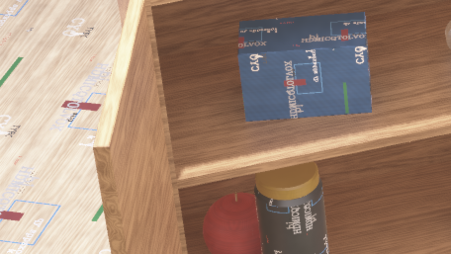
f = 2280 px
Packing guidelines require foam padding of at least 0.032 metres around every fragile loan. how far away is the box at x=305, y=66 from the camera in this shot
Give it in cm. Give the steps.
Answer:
Real size ≈ 12.5 cm
Endpoints: (240, 71), (368, 62)
Size in pixels = √((368 − 240)² + (71 − 62)²) = 128 px
Depth = focal length × real size / size in pixels = 2280 × 12.5 / 128 = 222.7 cm
